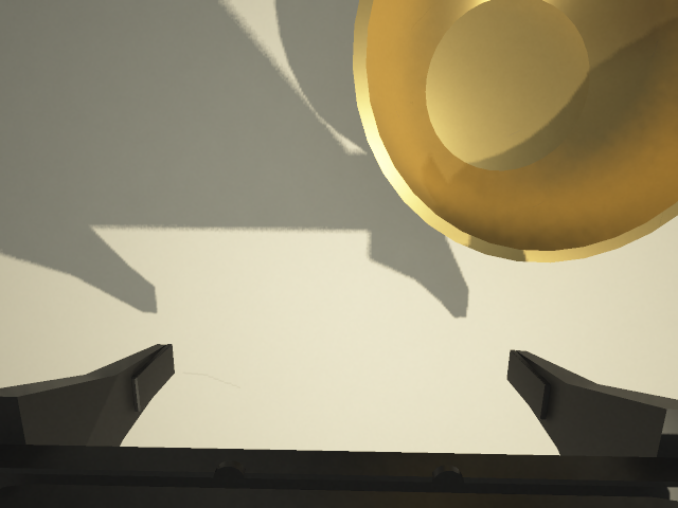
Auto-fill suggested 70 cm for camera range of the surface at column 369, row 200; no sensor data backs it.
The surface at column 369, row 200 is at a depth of 11.8 cm.
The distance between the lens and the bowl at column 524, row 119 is 10.8 cm.
